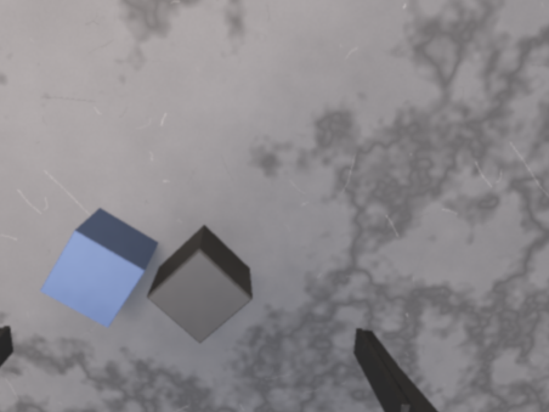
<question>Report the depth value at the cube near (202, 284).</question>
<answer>14.9 cm.</answer>
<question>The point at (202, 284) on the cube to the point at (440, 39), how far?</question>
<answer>13 cm.</answer>
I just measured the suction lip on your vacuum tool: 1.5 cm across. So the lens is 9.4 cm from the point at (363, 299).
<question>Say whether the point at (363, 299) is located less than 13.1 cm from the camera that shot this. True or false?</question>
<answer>True.</answer>
